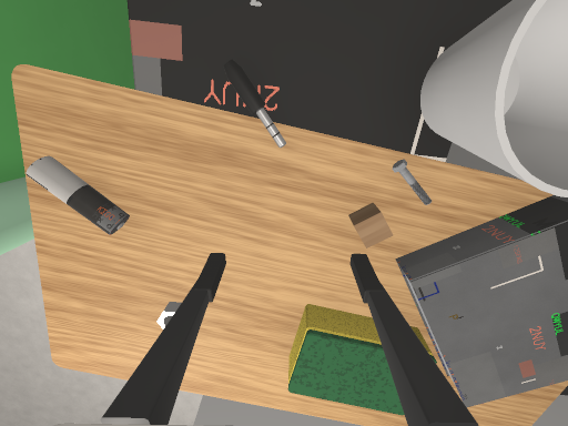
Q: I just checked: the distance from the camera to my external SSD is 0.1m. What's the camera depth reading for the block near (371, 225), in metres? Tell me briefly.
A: 0.19m, roughly.
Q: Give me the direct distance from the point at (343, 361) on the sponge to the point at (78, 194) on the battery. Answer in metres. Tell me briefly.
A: About 0.25m, straight-line.
